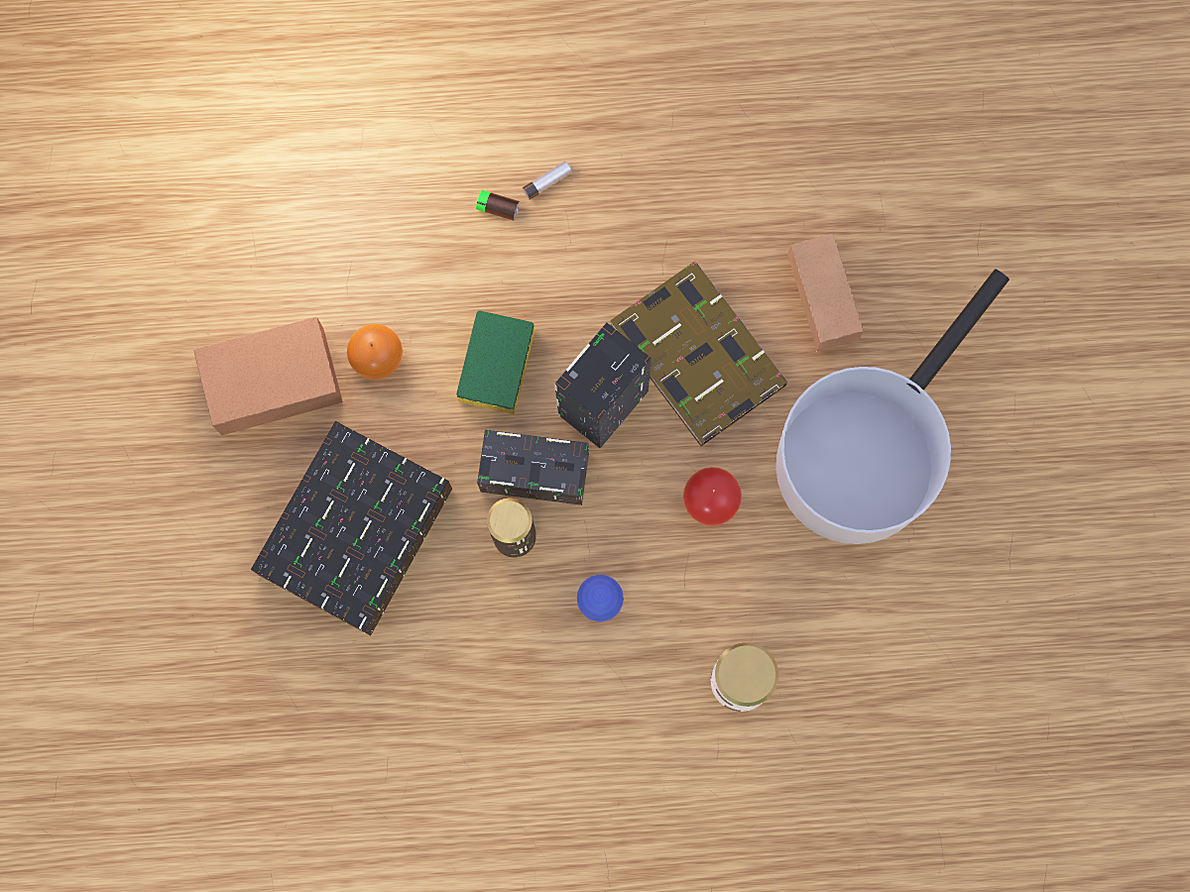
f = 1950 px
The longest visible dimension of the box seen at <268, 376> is 0.16 m.
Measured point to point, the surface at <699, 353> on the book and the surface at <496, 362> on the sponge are 0.25 m apart.
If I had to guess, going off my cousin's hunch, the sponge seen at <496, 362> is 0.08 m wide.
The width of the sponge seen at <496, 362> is 0.07 m.
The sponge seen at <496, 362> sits 2.41 m from the camera.
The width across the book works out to 0.13 m.
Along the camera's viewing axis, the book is 2.43 m out.
